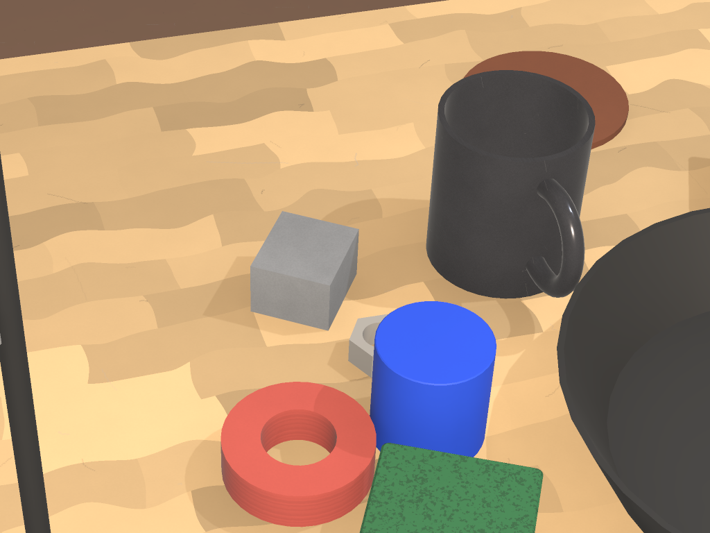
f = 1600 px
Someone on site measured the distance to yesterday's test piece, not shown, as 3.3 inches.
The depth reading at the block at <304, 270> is 29 inches.
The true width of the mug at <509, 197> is 3 inches.
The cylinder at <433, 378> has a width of 2 inches.
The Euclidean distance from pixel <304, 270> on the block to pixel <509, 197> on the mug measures 4 inches.
